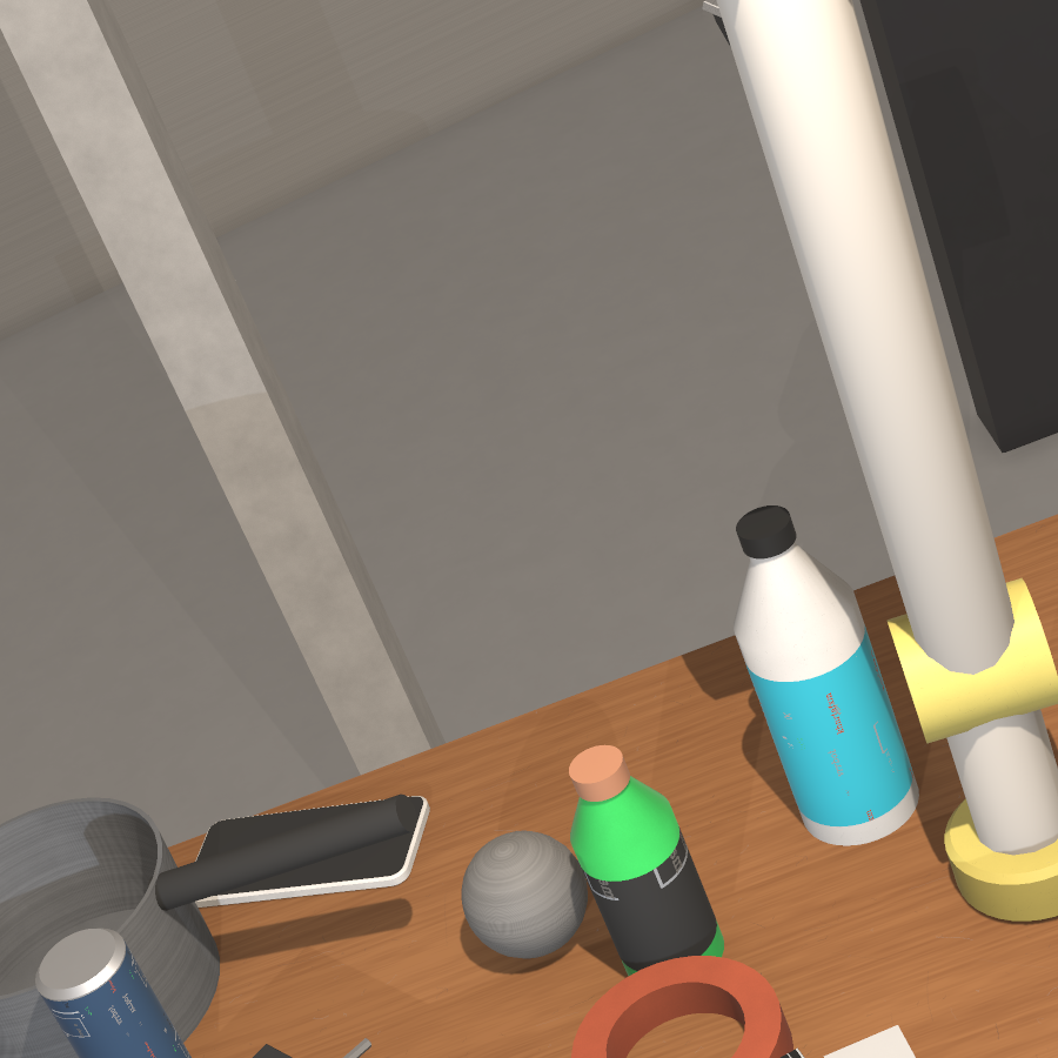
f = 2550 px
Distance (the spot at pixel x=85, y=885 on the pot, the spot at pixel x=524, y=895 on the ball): 0.34 metres
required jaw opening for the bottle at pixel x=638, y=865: 0.06 metres
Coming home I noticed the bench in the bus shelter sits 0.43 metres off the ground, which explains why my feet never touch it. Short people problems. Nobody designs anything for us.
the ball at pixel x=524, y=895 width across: 0.07 metres
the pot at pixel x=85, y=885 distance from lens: 1.61 metres
